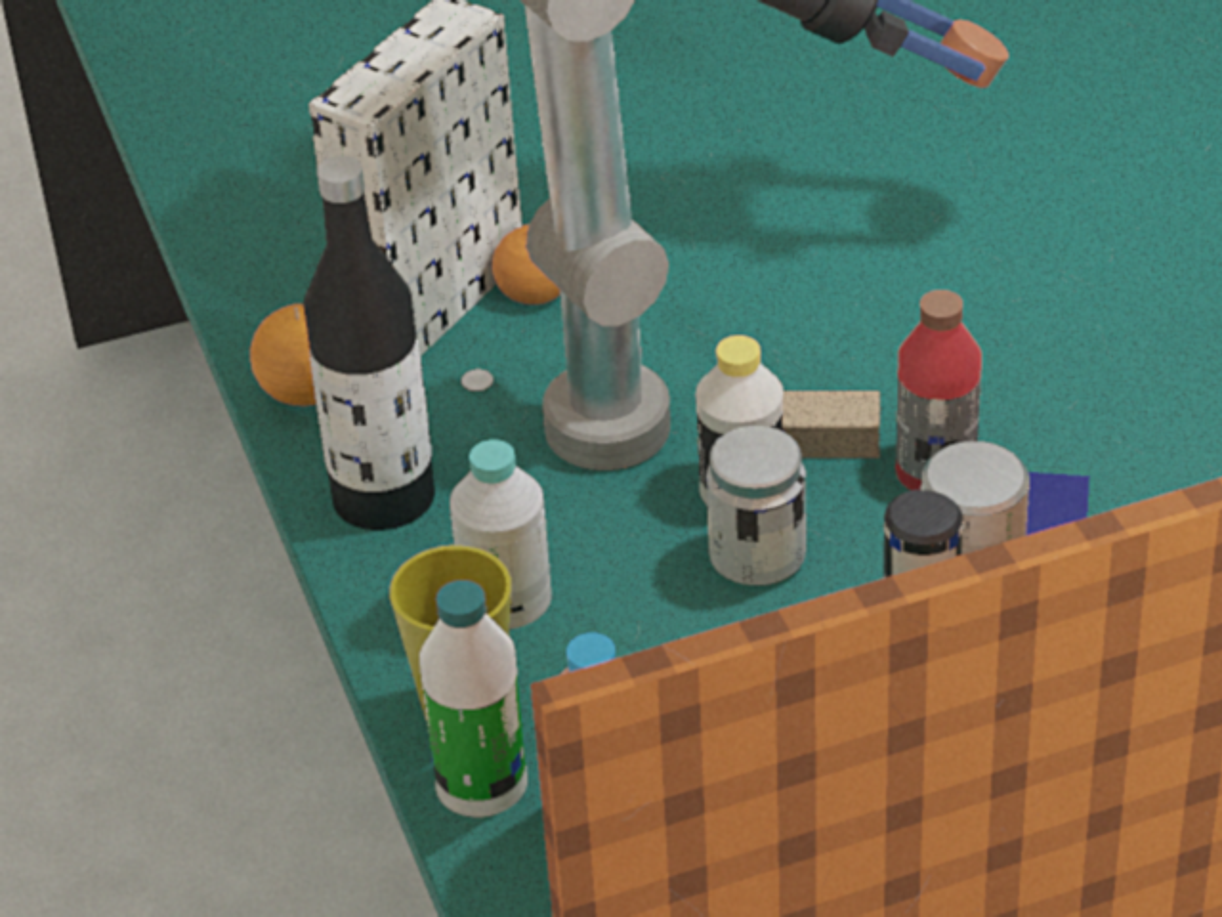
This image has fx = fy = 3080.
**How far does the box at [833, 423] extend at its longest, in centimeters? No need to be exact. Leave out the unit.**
7

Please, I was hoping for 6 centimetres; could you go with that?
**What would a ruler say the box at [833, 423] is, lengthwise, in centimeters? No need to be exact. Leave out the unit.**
7

